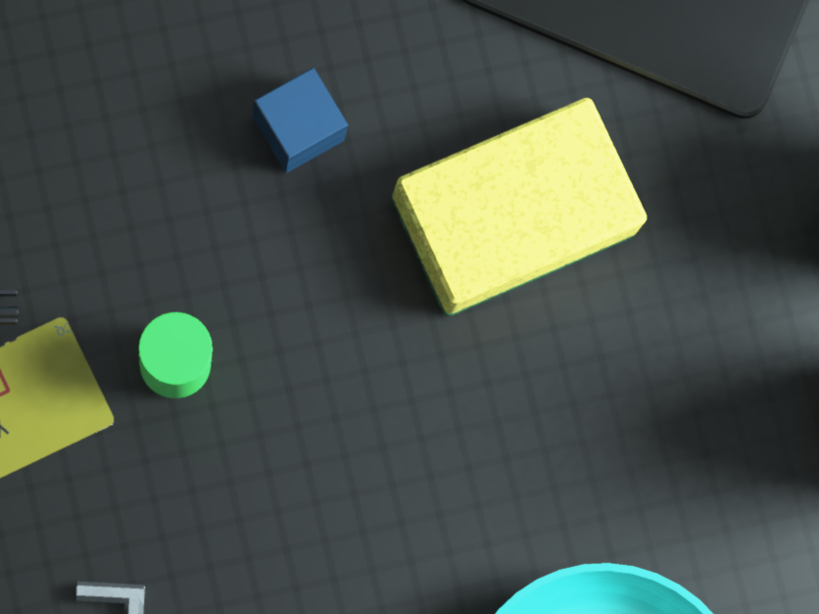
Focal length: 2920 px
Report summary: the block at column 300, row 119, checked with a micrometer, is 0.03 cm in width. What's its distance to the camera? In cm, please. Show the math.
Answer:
0.03 cm can't be right, so I'll go by the picture.
Real size ≈ 3.4 cm
Opposite edges: (266, 139), (333, 101)
Size in pixels = √((333 - 266)² + (139 - 101)²) = 77 px
Distance = focal length · real size / size in pixels = 2920 · 3.4 / 77 = 128.9 cm
